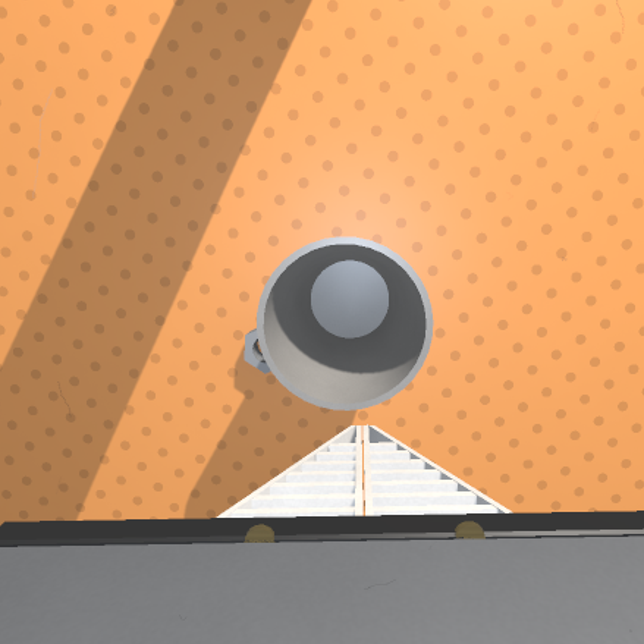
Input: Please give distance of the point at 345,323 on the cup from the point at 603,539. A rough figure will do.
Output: About 9 inches, straight-line.
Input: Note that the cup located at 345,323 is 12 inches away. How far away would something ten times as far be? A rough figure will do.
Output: It works out to 120 inches.
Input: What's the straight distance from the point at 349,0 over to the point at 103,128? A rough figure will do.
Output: It comes to 7 inches.
